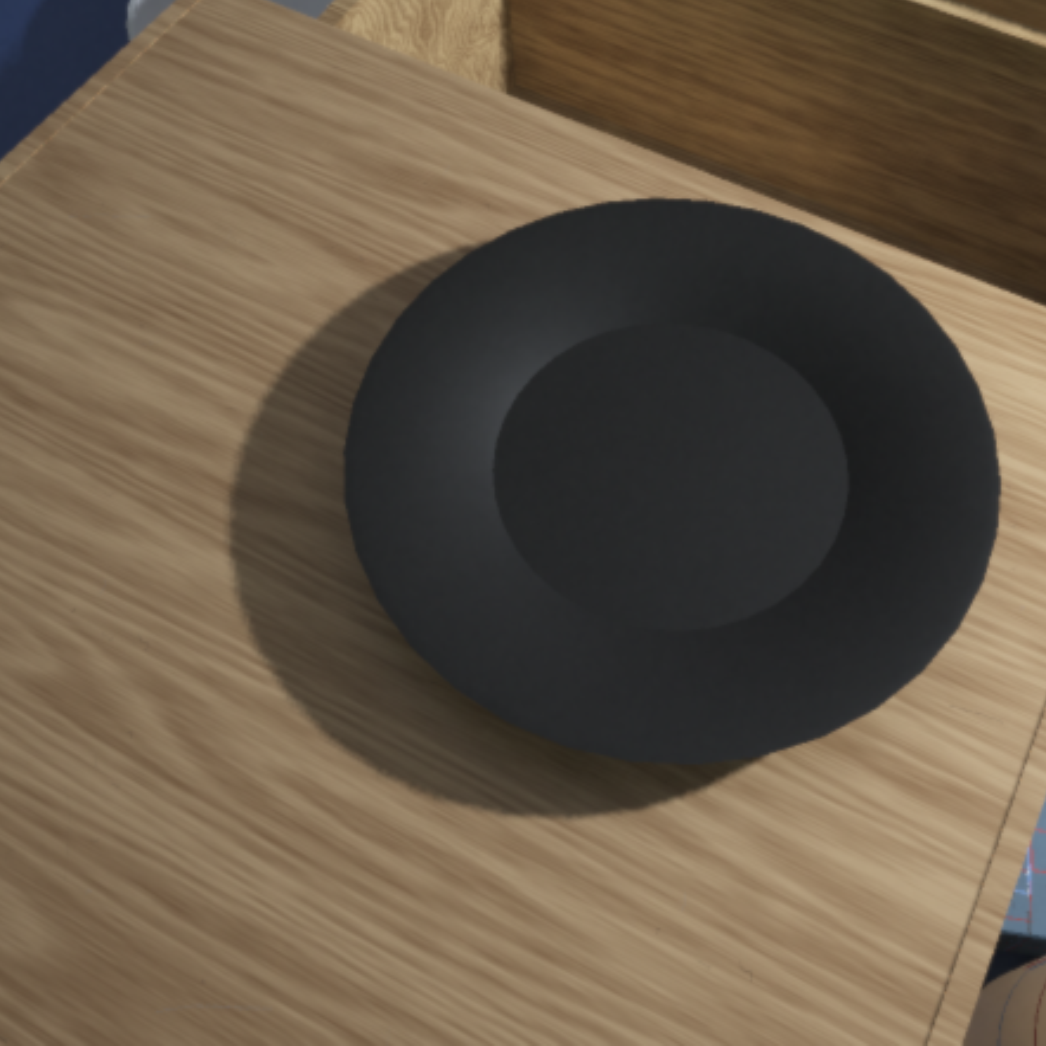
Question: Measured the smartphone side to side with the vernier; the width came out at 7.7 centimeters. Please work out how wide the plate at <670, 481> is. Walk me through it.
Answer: Depth ~ 28.4 cm
Endpoints: (344, 481), (999, 481)
Apparent size = 999 - 344 = 655 px
Focal length ~ 1180 px
Real size = depth * apparent size / focal length = 28.4 * 655 / 1180 = 15.8 cm
